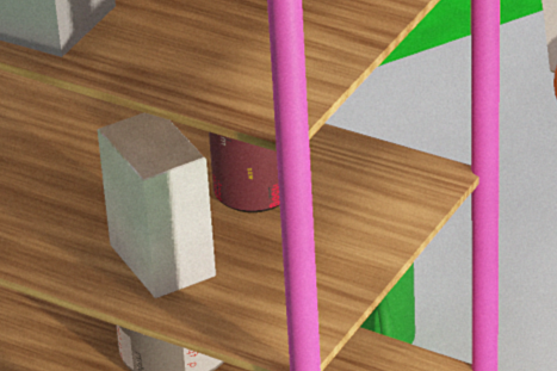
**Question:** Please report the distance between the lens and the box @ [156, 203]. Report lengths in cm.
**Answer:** 152

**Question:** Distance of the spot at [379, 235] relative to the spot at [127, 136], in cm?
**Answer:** 18

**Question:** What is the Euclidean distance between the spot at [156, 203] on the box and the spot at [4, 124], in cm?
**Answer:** 23

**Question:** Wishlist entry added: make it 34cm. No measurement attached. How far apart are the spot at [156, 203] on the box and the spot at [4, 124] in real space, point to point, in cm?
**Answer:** 23

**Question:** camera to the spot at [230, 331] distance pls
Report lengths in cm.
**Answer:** 153

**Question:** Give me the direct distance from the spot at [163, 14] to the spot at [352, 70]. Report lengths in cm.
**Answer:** 13

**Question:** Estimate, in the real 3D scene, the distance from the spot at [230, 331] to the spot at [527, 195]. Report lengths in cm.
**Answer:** 71

